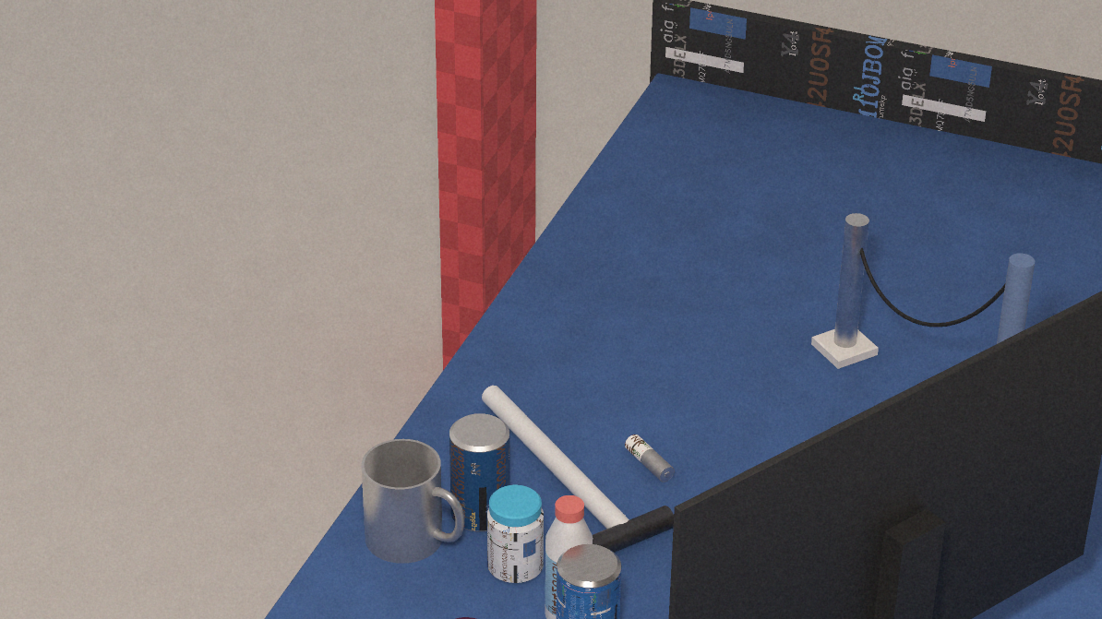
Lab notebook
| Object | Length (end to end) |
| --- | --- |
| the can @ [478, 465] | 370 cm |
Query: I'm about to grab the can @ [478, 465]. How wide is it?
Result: 6 cm
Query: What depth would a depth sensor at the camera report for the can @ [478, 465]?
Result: 267 cm
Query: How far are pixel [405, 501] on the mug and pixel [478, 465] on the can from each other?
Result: 9 cm
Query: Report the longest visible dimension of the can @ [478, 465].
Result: That 370 cm doesn't fit this picture. I'd estimate 13 cm.
